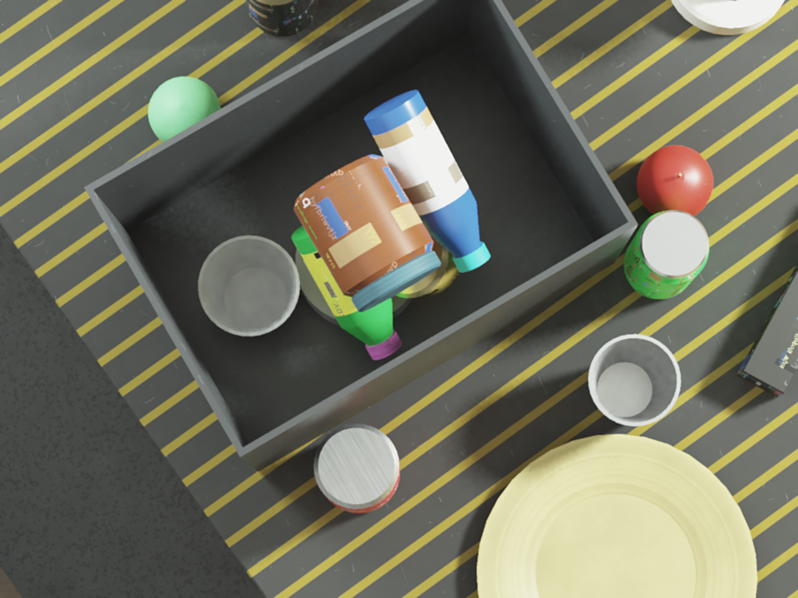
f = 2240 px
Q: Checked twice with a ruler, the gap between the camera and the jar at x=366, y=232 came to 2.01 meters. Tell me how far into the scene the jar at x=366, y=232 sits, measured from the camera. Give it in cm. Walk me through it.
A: Distance from the camera = 201.0 cm (given)
Answer: 201.0 cm
